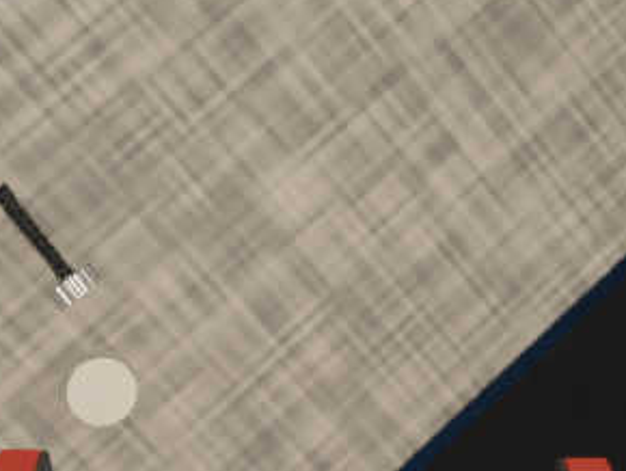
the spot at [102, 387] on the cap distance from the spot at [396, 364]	4.7 inches
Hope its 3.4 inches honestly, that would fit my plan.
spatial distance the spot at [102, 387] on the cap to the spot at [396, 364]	4.7 inches
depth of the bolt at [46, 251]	12.6 inches
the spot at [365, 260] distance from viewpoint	14.1 inches
